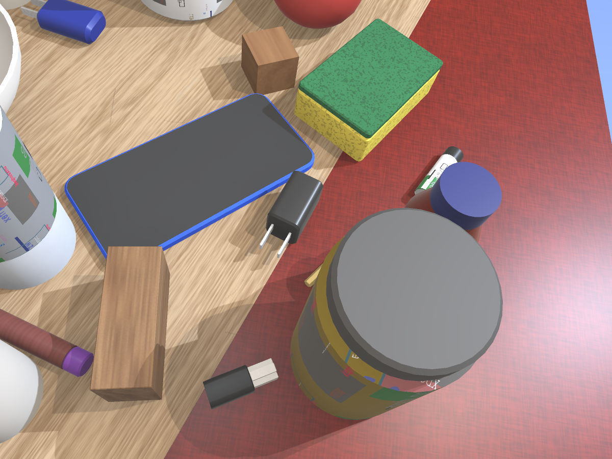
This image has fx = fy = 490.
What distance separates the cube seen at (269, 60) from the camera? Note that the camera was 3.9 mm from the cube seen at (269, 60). About 360 mm, going by the photo. Is 3.9 mm a typo?
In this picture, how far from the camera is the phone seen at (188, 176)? roughly 336 mm
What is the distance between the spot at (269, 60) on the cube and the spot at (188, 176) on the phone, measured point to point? roughly 105 mm
